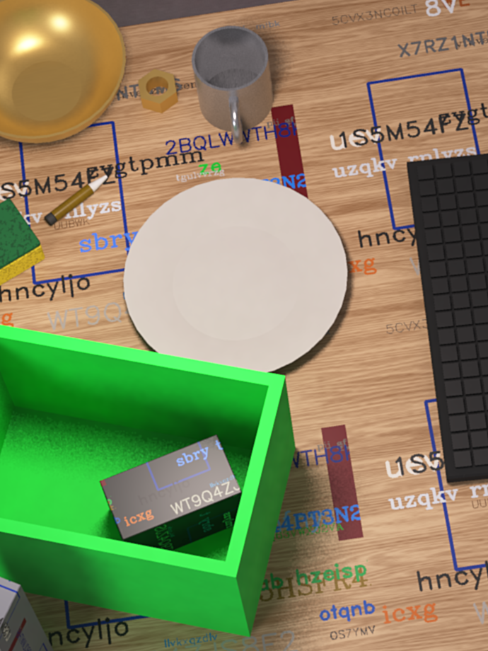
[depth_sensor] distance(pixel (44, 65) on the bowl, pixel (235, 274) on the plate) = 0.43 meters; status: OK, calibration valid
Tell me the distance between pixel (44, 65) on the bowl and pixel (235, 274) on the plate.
0.43 meters.
